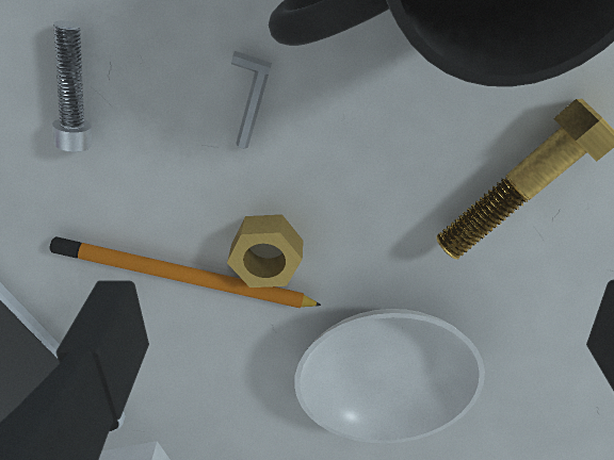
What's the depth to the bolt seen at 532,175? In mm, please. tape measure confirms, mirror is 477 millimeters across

234 millimeters

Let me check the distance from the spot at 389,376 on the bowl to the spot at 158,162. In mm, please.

183 millimeters

